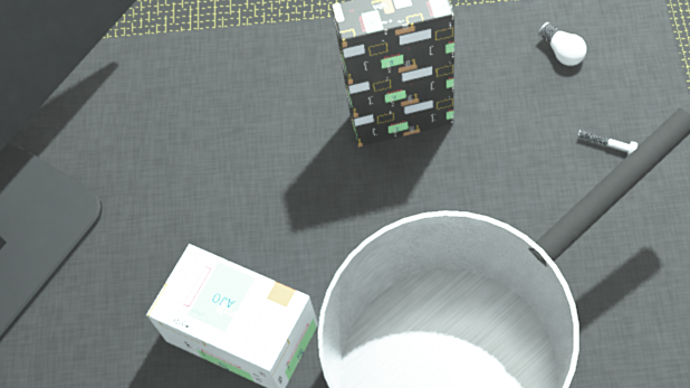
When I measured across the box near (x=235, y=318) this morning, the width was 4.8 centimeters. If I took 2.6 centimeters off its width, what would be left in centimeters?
2.2
